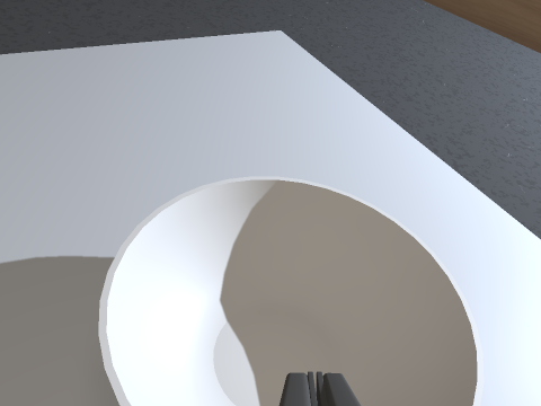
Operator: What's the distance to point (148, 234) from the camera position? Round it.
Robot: 9 inches
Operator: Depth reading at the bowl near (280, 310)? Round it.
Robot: 10 inches
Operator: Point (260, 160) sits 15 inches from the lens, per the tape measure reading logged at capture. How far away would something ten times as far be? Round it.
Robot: 150 inches
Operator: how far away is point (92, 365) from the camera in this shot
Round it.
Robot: 9 inches
